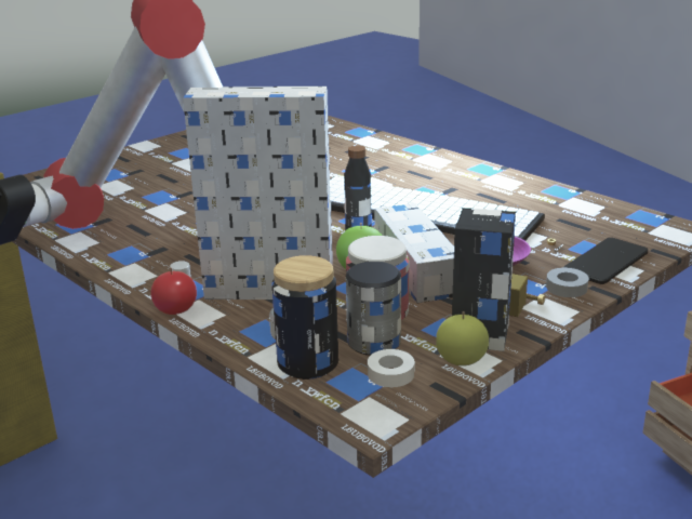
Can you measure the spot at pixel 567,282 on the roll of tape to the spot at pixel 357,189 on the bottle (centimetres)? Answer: around 39.2 centimeters
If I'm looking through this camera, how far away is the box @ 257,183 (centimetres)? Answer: around 126.4 centimeters
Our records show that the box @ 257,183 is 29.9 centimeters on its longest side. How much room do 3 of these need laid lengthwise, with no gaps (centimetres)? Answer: 89.7 centimeters
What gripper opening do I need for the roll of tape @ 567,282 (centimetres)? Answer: around 5.7 centimeters
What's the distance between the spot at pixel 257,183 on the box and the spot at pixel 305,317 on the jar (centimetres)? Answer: around 23.7 centimeters
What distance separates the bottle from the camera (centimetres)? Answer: around 141.9 centimeters
